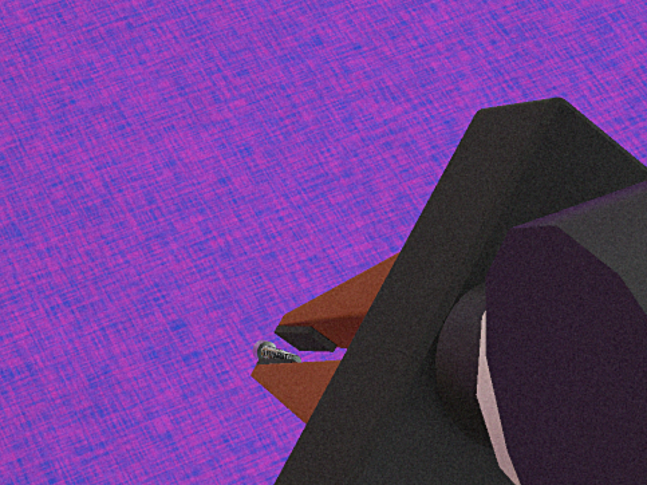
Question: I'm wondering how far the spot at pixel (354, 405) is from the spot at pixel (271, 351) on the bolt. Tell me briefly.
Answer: Around 10.2 cm.

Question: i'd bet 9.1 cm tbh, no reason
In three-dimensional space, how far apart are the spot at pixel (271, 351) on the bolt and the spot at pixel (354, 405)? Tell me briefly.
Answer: Looks like 10.2 cm.

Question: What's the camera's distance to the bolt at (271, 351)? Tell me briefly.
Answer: I'd say 58.9 cm.

